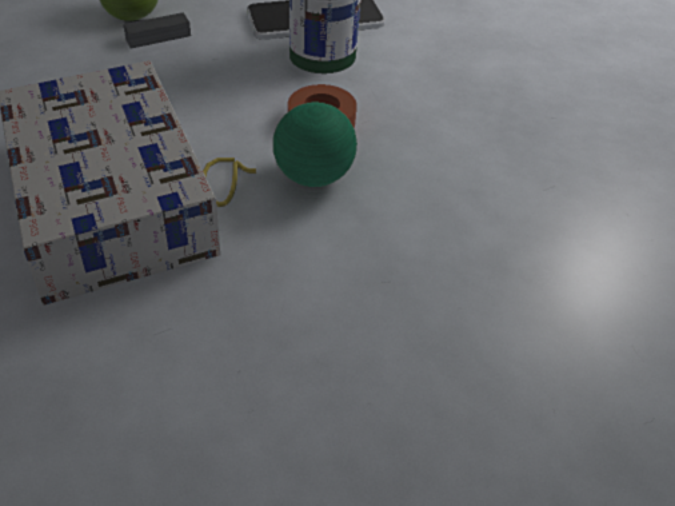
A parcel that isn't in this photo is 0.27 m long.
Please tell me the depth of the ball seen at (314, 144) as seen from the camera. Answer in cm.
52.8
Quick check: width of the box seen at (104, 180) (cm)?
12.6
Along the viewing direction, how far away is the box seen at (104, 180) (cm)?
49.4
